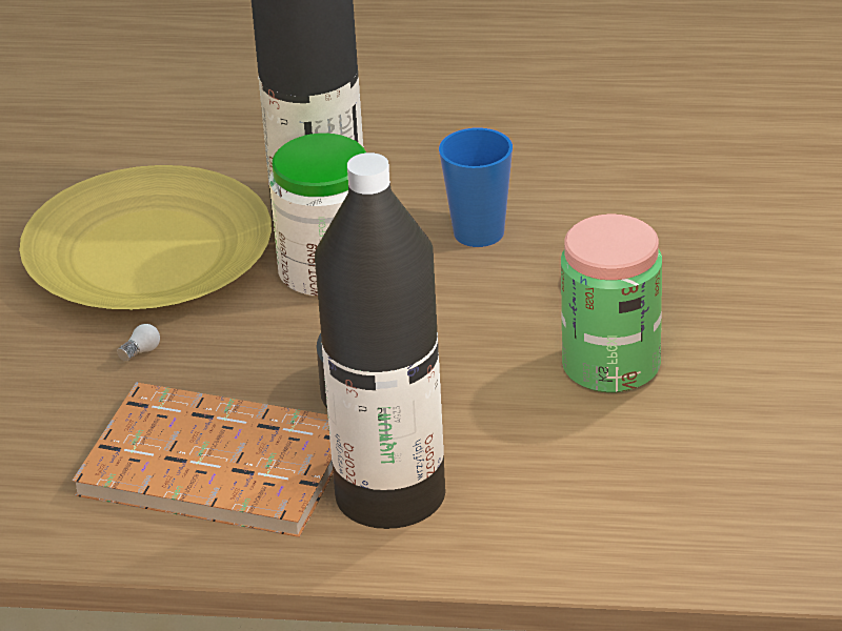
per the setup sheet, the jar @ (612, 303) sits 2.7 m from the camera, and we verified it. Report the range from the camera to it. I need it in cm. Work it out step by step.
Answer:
Depth = 270.0 cm (given)
So the depth is 270.0 cm.
